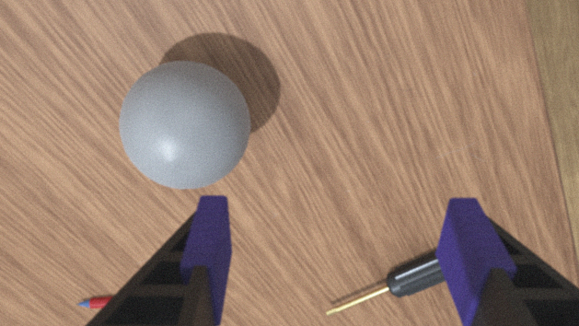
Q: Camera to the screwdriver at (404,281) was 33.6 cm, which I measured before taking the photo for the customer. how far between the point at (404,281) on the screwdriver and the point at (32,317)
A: Straight-line distance, the point at (404,281) on the screwdriver to the point at (32,317): 34.4 cm.
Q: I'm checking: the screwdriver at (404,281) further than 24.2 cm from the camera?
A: Yes.
